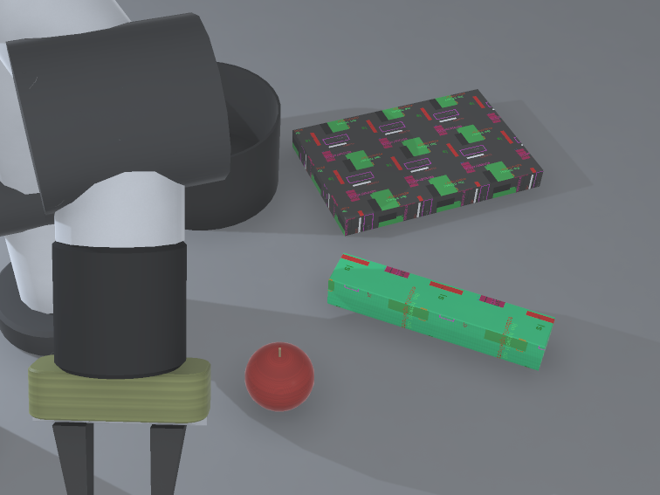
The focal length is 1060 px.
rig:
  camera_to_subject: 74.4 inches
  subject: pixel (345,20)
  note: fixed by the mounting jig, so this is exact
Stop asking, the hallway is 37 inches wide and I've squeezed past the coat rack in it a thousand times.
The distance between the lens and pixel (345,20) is 74.4 inches.
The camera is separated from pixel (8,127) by 40.6 inches.
